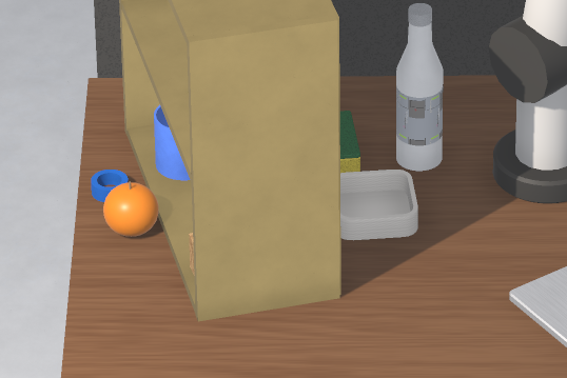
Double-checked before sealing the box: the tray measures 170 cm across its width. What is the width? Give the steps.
170 cm can't be right, so I'll go by the picture.
Depth ≈ 488.8 cm
Opposite edges: (340, 204), (416, 204)
Size in the image = 416 − 340 = 76 px
Focal length ≈ 3820 px
Physical size = depth × size in the image / focal length = 488.8 × 76 / 3820 = 9.7 cm
